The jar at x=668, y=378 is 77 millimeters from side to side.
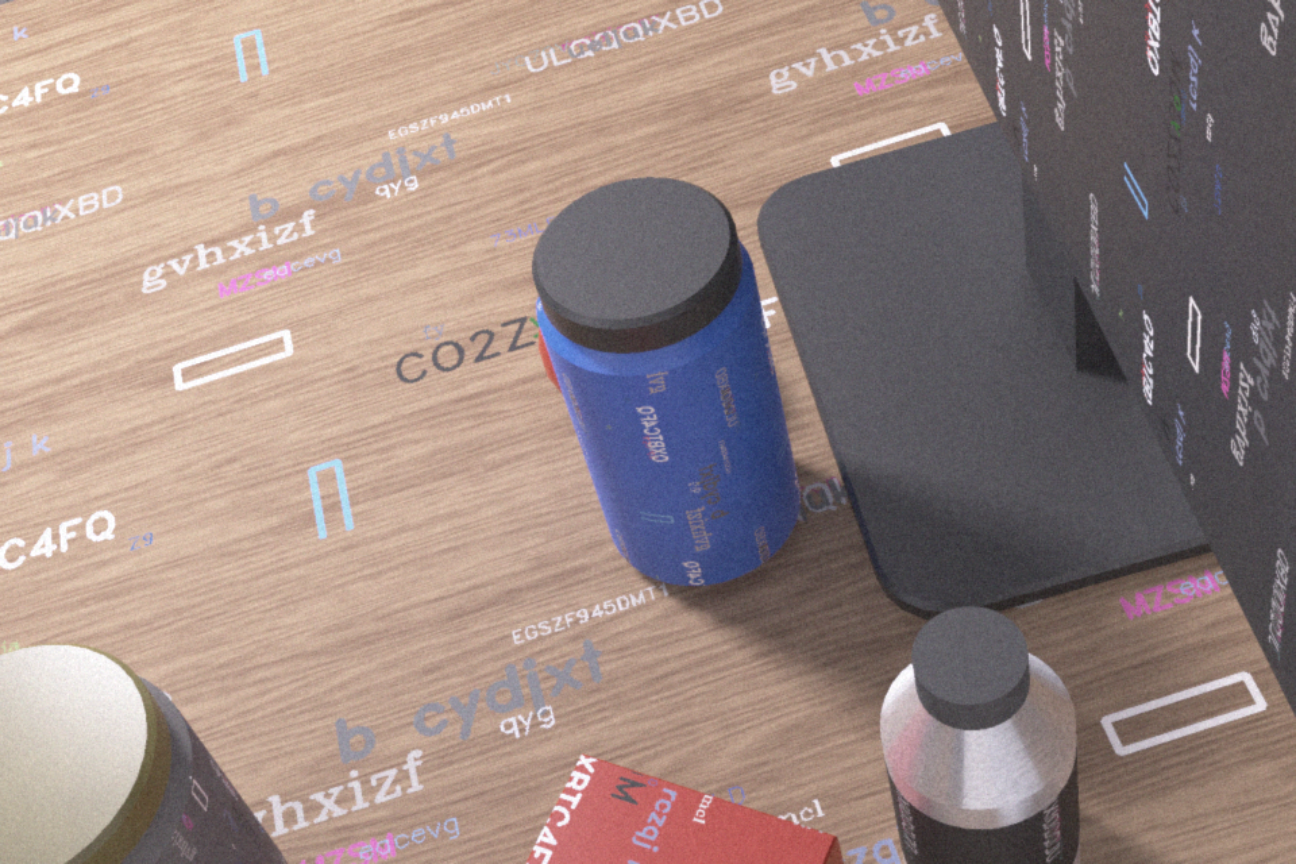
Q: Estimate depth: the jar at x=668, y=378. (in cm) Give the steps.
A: True span = 7.7 cm, as given
Opposite edges: (566, 403), (772, 360)
Span in the image = sqrt((772 - 566)^2 + (403 - 360)^2) = 210 px
Focal length: about 1920 px
Depth = focal length * true span / span in the image = 1920 * 7.7 / 210 = 70.4 cm
